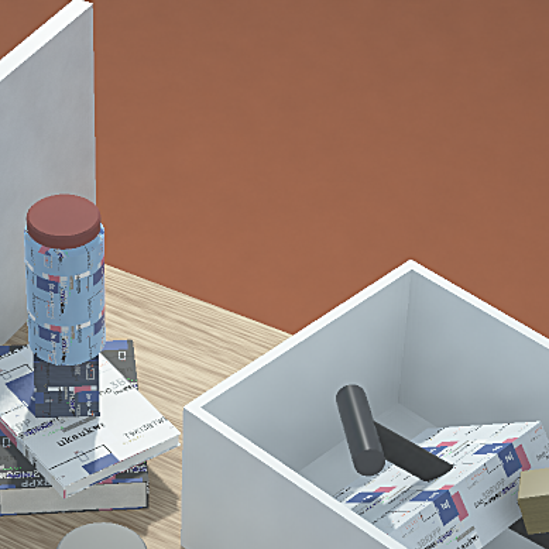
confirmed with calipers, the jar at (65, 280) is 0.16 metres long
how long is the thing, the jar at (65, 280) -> 0.16 metres.
